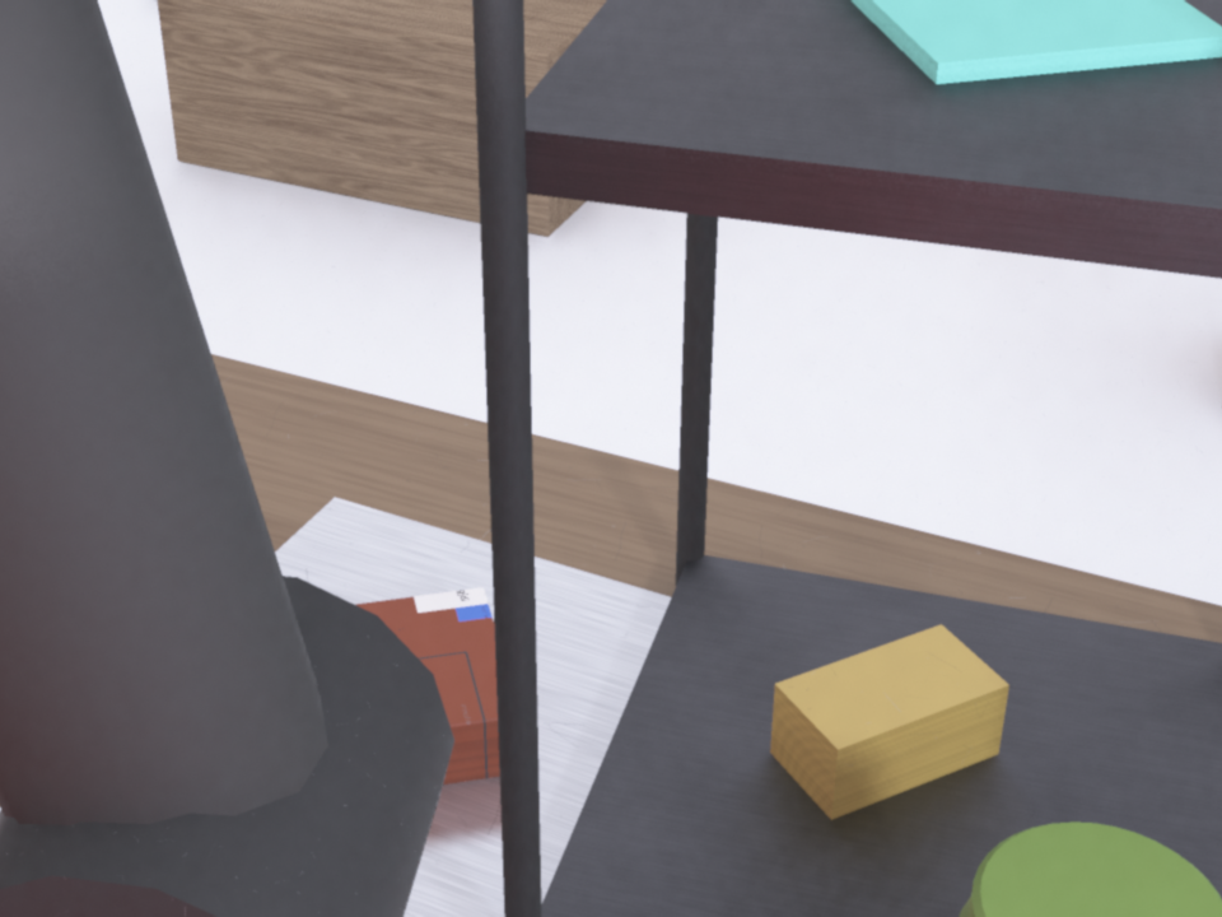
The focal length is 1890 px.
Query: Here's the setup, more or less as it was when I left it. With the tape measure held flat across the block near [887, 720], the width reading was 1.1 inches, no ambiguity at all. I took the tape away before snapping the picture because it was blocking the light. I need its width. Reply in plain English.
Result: 1.1 inches
